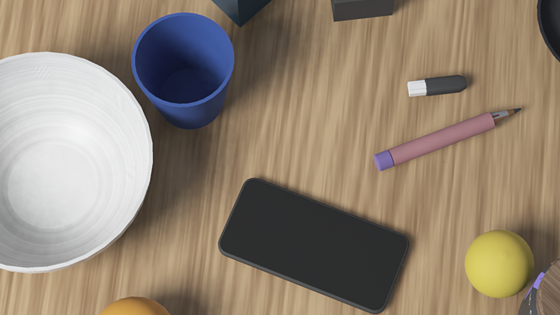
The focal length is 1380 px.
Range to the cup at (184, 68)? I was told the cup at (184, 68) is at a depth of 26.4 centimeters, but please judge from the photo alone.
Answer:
123.3 centimeters.
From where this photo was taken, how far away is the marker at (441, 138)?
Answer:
119.7 centimeters.
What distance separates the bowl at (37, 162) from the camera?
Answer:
120.6 centimeters.
